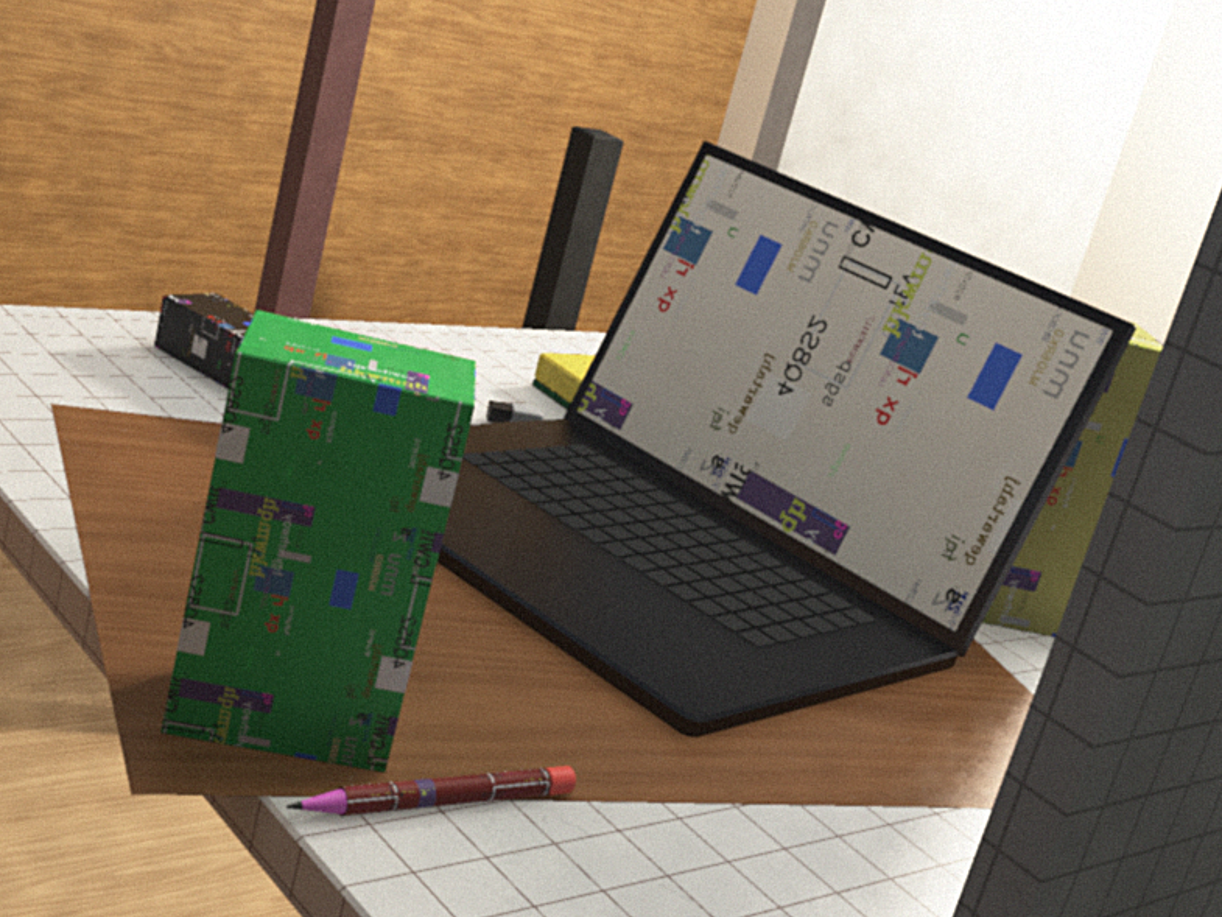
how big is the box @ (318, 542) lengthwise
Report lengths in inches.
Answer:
7.2 inches
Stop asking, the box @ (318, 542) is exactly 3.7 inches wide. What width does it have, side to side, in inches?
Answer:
3.7 inches
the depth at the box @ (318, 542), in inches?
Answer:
28.5 inches
